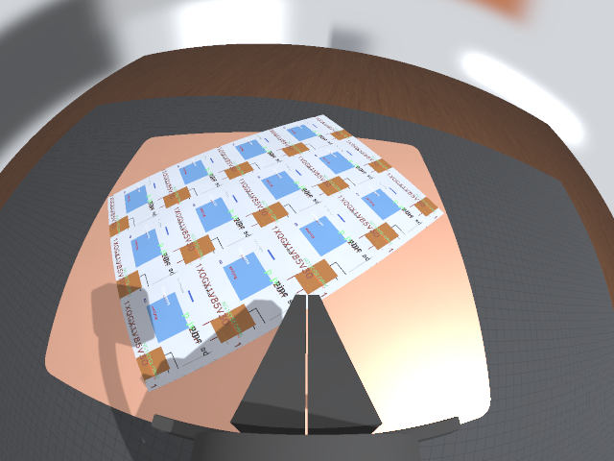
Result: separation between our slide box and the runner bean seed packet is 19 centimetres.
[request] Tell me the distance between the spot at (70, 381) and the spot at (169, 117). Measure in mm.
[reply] 365mm
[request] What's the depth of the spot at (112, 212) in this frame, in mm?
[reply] 205mm
